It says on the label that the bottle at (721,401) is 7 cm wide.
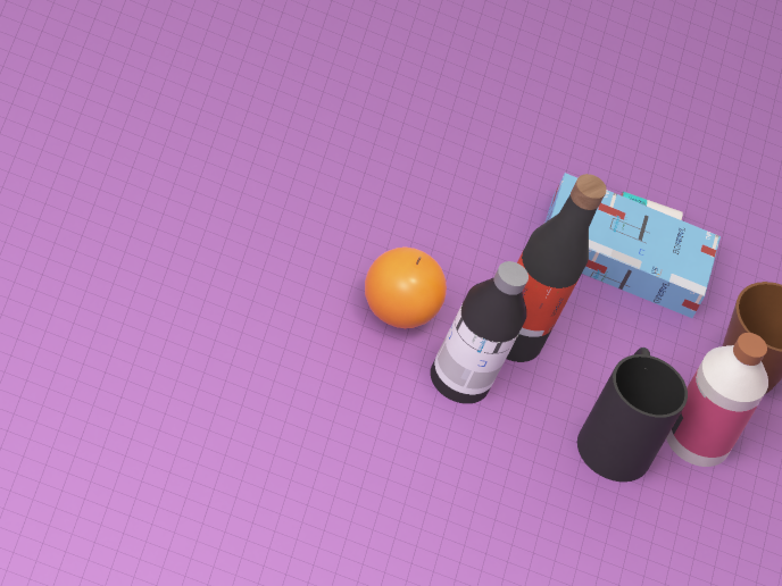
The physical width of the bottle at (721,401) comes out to 7 cm.
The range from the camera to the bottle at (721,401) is 427 cm.
